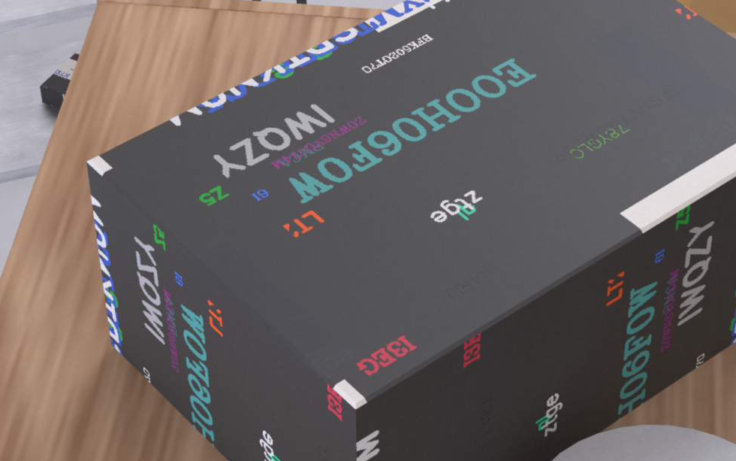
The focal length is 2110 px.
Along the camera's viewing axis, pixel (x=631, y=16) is 55 centimetres out.
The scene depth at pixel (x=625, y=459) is 50 centimetres.
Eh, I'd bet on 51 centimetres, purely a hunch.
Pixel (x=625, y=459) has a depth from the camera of 50 centimetres.
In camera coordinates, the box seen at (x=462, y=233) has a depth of 49 centimetres.
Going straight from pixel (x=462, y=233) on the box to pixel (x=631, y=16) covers 9 centimetres.
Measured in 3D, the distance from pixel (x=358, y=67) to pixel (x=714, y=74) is 9 centimetres.
